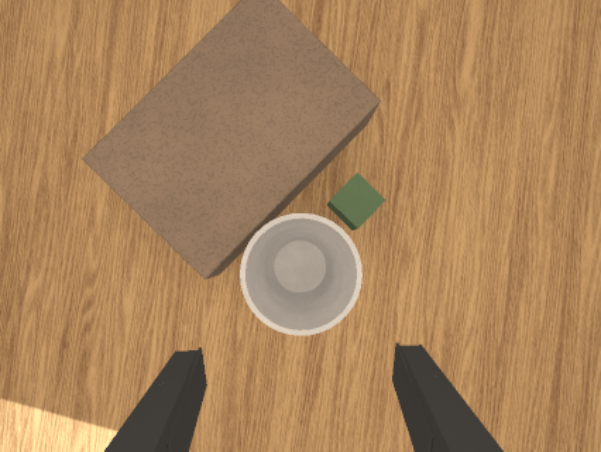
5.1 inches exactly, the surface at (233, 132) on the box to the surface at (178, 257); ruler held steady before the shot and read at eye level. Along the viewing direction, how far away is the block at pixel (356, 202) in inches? roughly 13 inches
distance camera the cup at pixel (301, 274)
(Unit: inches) roughly 14 inches
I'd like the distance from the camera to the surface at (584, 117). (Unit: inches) roughly 14.6 inches
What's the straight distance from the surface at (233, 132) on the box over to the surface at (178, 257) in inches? 5.1 inches
